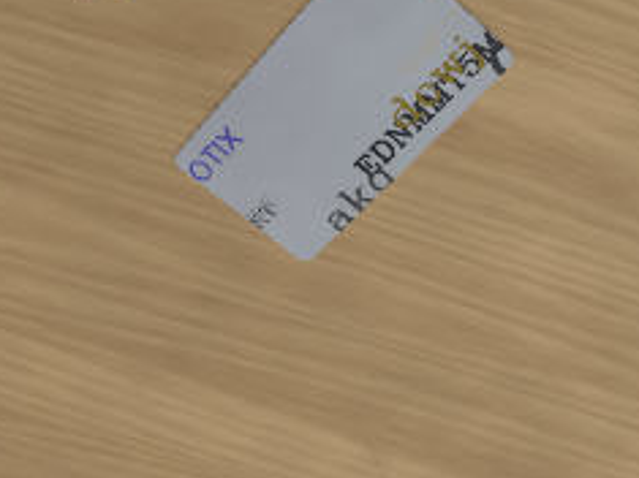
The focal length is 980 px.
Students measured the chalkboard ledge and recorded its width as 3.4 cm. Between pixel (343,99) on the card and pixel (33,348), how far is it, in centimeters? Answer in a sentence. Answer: Going straight from pixel (343,99) on the card to pixel (33,348) covers 13.3 cm.
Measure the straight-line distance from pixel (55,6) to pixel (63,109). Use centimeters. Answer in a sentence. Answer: The vector from pixel (55,6) to pixel (63,109) has a length of 3 cm.
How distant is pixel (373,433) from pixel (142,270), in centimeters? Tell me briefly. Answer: The 3D distance between pixel (142,270) and pixel (373,433) comes to 10.1 cm.
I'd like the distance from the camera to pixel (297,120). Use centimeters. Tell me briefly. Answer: Pixel (297,120) is at a depth of 28.5 cm.
